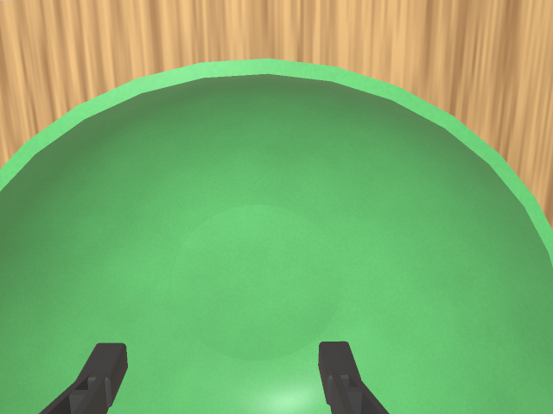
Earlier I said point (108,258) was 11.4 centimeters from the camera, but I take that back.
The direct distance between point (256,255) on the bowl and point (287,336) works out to 3.5 centimeters.
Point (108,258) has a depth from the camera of 15.9 centimeters.
